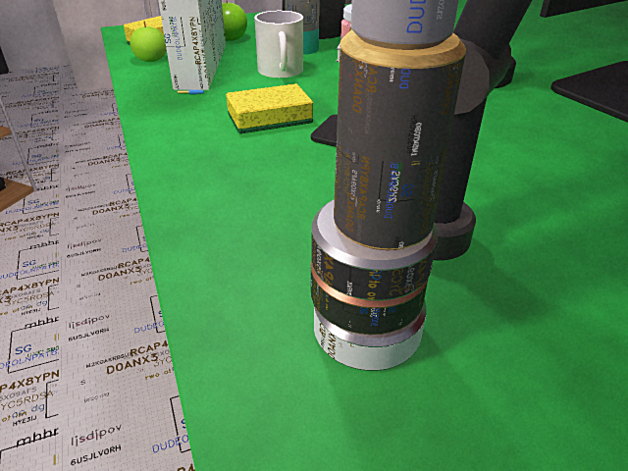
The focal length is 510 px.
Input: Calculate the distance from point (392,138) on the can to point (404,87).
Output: 28 mm
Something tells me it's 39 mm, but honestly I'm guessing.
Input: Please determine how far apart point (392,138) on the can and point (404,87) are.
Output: 28 mm
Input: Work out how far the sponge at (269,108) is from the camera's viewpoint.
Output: 667 mm
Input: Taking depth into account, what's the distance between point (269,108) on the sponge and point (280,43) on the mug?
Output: 163 mm
